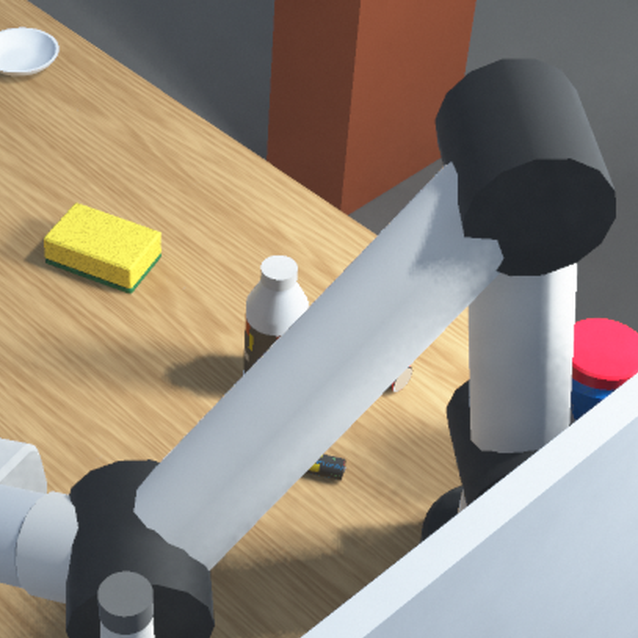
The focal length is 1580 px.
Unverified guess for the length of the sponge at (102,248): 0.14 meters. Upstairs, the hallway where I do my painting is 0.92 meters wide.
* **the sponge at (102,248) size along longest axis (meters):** 0.1
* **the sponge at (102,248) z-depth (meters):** 1.46
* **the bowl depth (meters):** 1.72
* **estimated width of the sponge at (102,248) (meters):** 0.07
